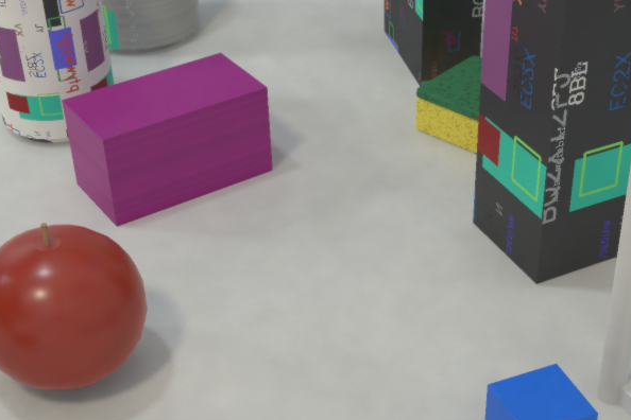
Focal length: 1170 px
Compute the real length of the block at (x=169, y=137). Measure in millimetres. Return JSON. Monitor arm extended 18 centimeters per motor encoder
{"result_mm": 113}

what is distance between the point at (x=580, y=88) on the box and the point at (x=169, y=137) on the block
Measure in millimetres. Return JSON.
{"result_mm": 226}

